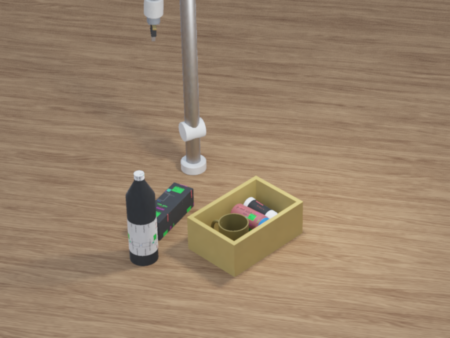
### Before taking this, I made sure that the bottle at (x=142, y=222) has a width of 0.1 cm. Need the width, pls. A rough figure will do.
It looks closer to 0.1 meters, so I'd double-check that 0.1 cm.

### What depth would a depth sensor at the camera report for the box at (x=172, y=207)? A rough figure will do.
4.5 meters

